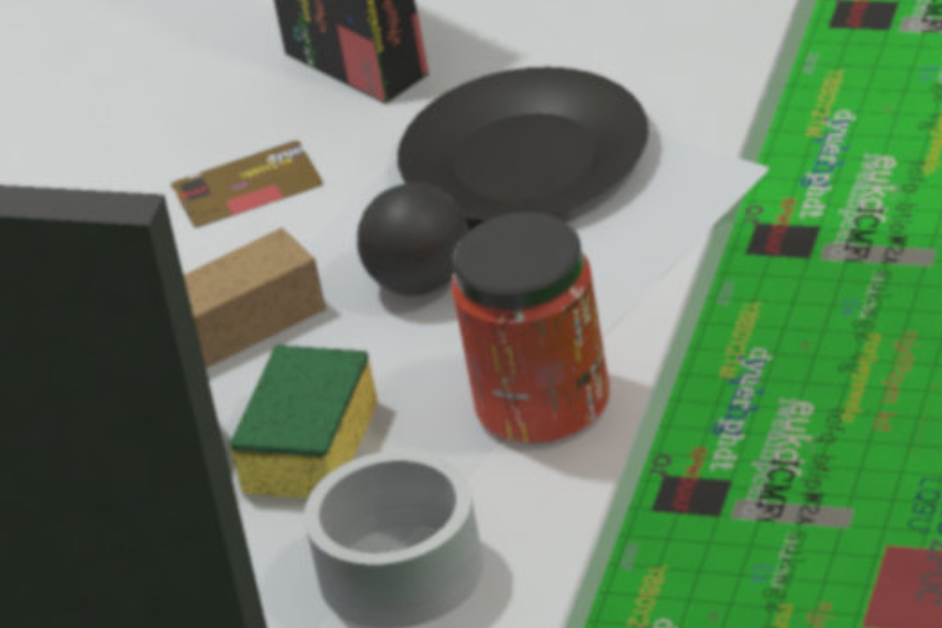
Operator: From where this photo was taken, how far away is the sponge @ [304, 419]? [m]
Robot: Relative to the camera, the sponge @ [304, 419] sits at a depth of 2.45 m.
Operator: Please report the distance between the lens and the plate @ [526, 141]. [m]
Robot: The camera sees the plate @ [526, 141] at a depth of 2.67 m.
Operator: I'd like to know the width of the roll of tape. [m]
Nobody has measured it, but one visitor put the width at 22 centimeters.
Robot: The roll of tape measures 0.09 m across.
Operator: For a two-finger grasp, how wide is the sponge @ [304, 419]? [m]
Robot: The width of the sponge @ [304, 419] is 0.07 m.
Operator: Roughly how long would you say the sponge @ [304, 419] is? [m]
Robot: The span of the sponge @ [304, 419] along its longest direction is 0.1 m.
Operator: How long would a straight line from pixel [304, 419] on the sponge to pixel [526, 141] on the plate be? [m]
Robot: Between pixel [304, 419] on the sponge and pixel [526, 141] on the plate, the distance is 0.31 m.
